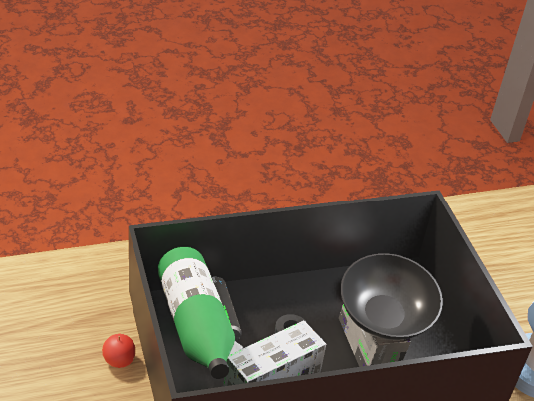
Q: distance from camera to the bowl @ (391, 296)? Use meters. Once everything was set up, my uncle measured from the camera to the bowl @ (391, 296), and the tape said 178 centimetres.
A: 1.78 metres.
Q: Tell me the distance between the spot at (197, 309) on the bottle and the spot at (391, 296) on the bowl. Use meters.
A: About 0.37 metres.
